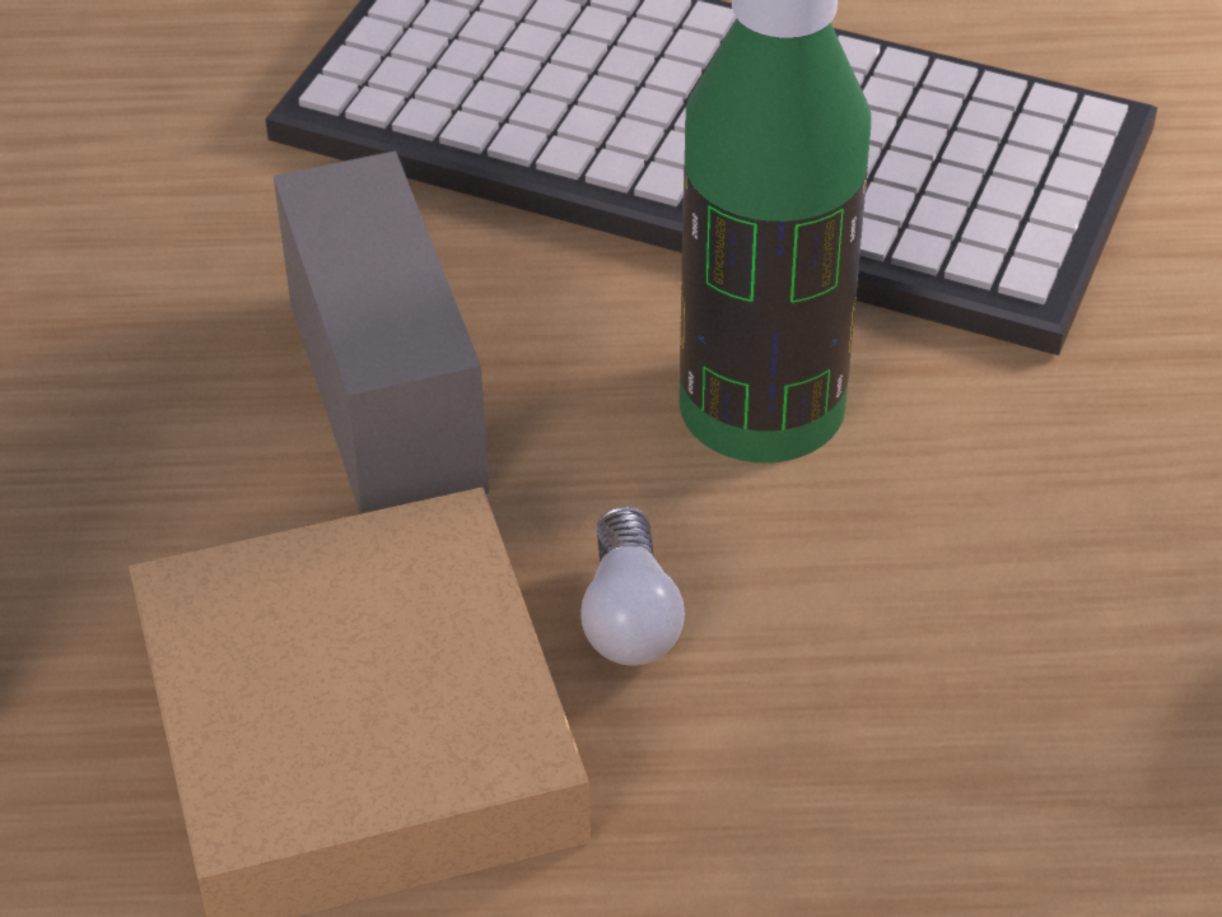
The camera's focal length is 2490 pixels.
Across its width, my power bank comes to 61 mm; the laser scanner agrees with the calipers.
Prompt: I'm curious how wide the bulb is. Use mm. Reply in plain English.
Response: 26 mm wide.

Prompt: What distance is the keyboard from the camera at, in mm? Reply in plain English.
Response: The depth is 900 mm.

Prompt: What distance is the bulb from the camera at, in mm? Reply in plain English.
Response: About 733 mm from the camera.

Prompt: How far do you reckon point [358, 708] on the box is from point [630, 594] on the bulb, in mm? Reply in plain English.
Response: About 88 mm apart.

